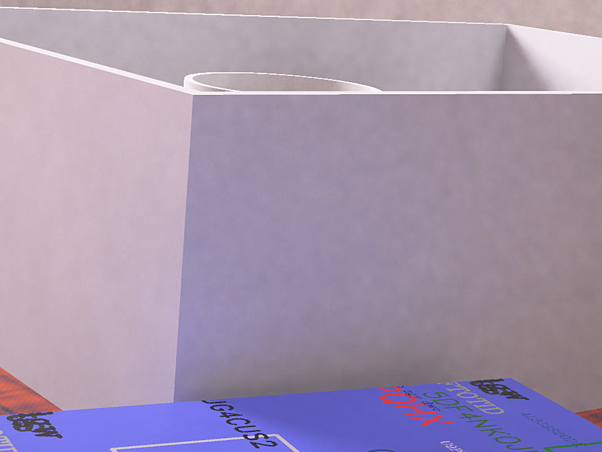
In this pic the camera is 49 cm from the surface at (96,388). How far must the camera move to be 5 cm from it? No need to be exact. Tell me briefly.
It works out to 44 cm.

